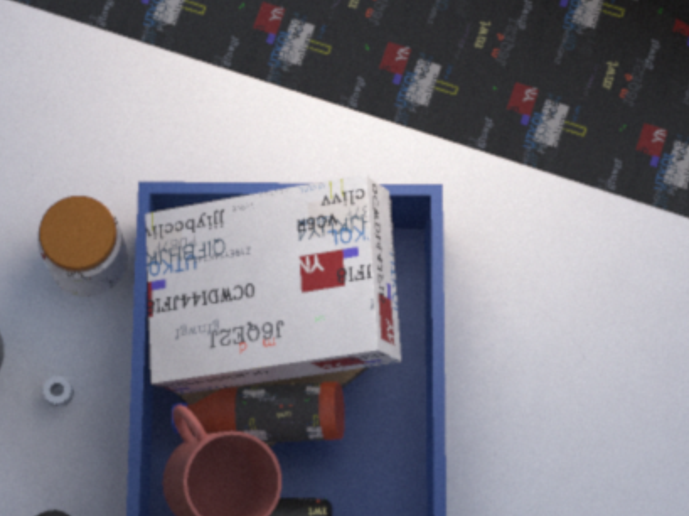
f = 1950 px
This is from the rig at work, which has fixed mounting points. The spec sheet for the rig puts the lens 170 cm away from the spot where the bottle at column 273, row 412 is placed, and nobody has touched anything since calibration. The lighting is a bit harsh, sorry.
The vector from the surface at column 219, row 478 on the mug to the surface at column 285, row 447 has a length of 10 cm.
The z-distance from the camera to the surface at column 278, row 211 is 167 cm.
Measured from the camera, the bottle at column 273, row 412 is 170 cm away.
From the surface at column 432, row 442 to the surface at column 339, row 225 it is 21 cm.
